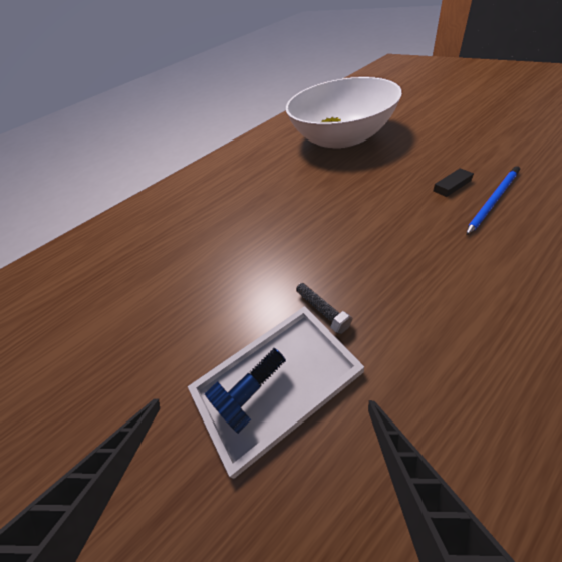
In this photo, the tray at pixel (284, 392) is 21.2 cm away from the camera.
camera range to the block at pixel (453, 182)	32.1 cm
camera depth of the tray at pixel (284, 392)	21.2 cm
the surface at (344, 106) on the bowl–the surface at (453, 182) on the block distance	24.4 cm
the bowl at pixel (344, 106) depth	47.2 cm
